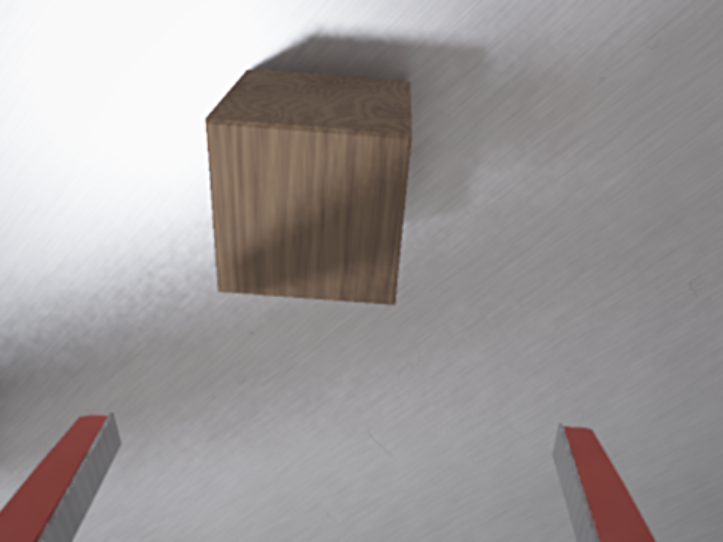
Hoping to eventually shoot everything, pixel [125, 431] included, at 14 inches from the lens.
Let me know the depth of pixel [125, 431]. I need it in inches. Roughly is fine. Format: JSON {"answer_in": 11}
